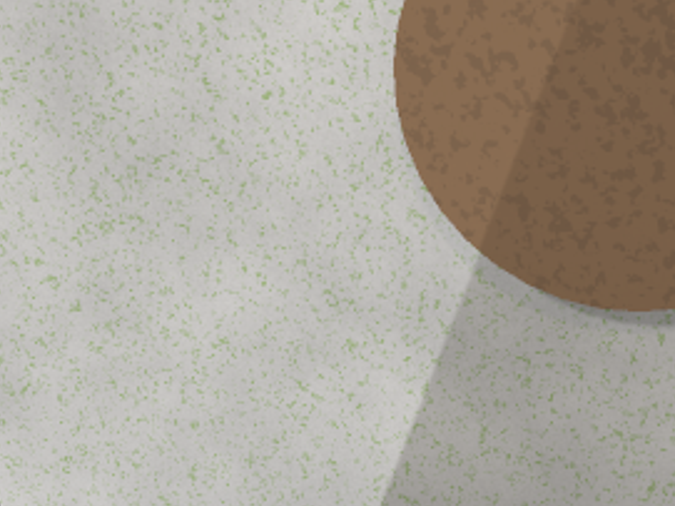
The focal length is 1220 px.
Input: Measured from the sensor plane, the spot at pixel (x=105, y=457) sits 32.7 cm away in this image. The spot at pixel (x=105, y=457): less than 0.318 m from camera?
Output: nope
